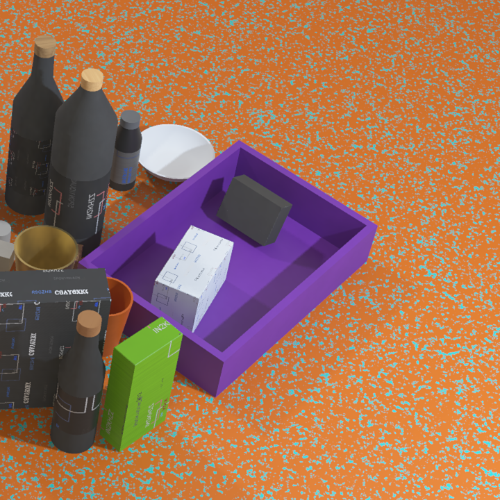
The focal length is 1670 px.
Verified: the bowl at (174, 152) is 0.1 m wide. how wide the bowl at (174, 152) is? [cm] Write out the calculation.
True size = 10.0 cm (as stated)
Answer: 10.0 cm
